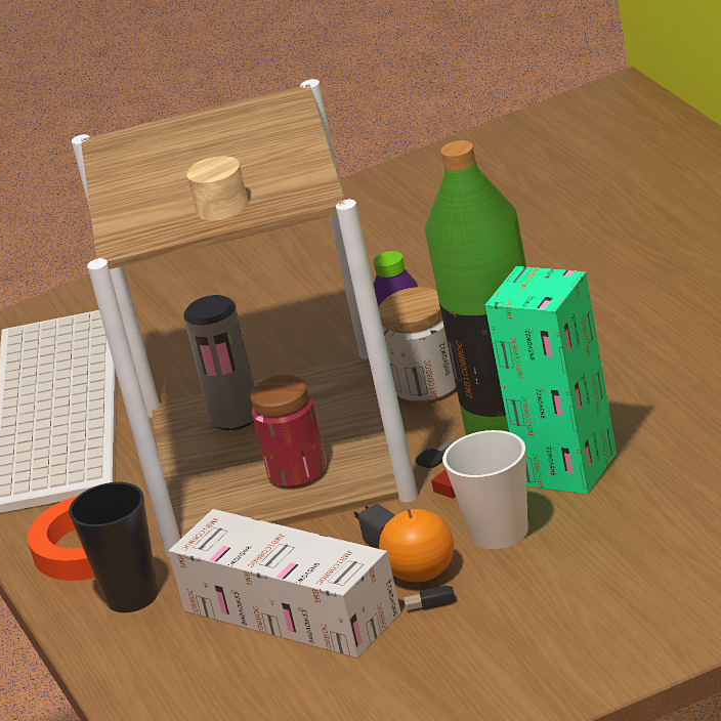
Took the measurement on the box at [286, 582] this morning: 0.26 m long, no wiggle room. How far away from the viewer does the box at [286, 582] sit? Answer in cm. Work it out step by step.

True span = 26.0 cm, as given
Endpoints: (169, 553), (399, 611)
Span in pixels = sqrt((399 - 169)^2 + (611 - 553)^2) = 237 px
Focal length ≈ 2990 px
Depth = focal length * true span / span in pixels = 2990 * 26.0 / 237 = 328.0 cm
